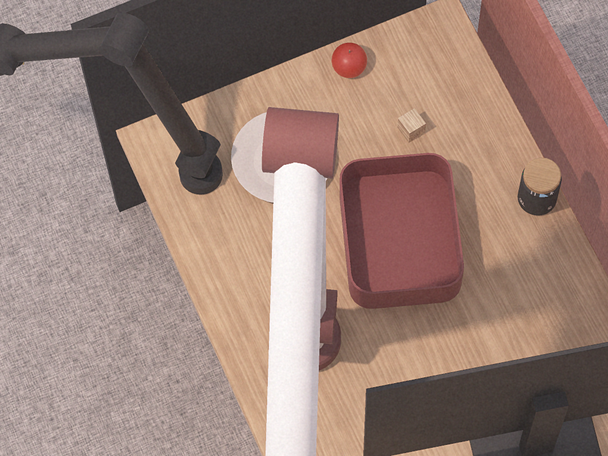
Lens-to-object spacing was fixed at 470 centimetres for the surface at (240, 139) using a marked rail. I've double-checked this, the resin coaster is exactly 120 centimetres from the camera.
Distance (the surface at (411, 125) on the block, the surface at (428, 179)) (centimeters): 13
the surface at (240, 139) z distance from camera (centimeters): 470
